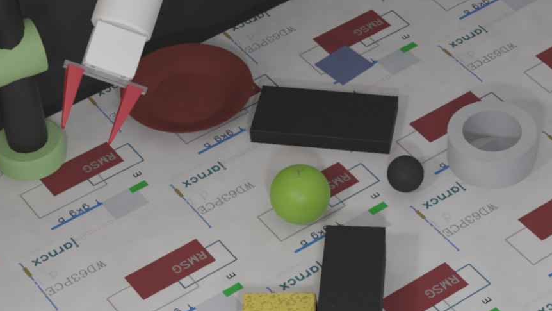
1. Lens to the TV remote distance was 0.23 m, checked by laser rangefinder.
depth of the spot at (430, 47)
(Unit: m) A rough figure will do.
2.3 m
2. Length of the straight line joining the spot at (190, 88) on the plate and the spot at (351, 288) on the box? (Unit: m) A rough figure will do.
0.5 m
